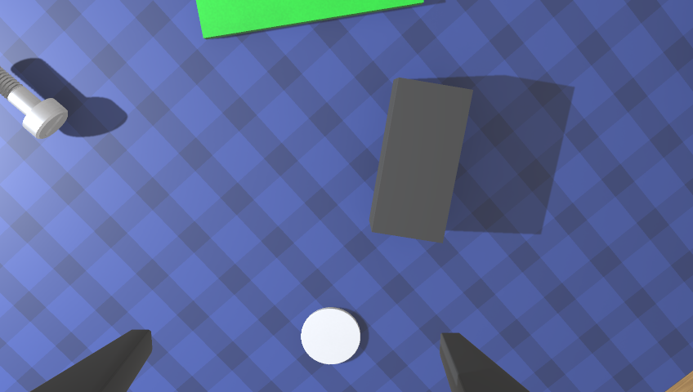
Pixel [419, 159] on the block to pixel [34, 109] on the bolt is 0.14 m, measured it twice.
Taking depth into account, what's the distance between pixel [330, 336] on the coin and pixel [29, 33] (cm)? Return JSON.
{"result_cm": 16.6}
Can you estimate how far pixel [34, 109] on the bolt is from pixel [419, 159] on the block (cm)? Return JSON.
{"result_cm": 14}
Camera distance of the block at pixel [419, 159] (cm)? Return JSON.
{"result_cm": 19.6}
